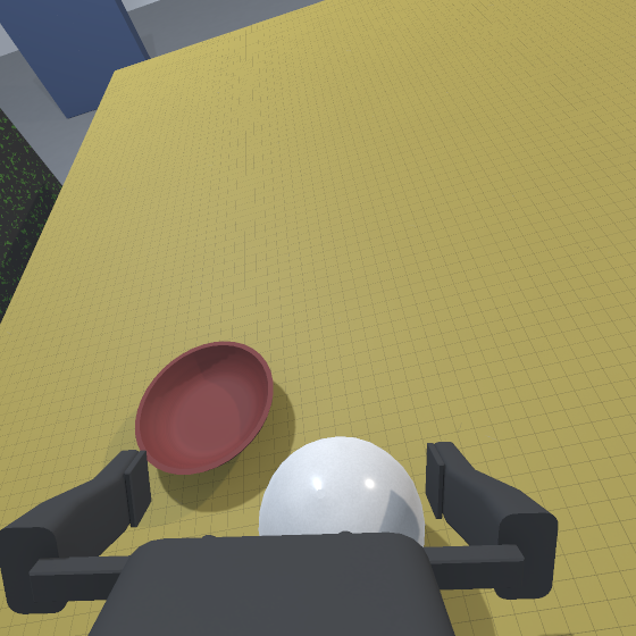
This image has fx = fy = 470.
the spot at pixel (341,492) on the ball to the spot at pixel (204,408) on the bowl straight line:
5 inches
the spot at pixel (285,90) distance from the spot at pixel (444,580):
21 inches
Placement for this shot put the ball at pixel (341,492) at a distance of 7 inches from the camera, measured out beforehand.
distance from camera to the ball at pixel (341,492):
7 inches
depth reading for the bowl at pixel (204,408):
12 inches
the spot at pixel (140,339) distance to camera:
14 inches
